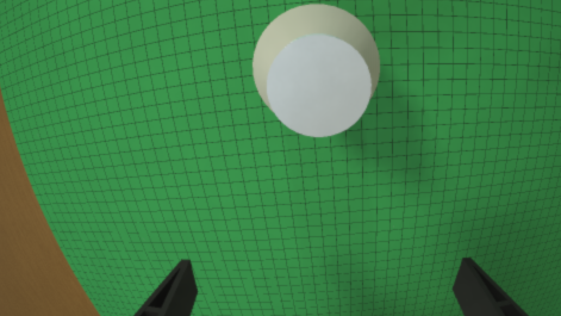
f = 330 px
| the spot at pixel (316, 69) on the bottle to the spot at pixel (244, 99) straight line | 5.7in. |
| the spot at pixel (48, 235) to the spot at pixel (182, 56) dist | 70in. |
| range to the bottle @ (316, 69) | 3.5in. |
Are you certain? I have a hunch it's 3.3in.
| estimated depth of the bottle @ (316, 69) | 3.5in. |
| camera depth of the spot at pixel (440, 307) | 11.9in. |
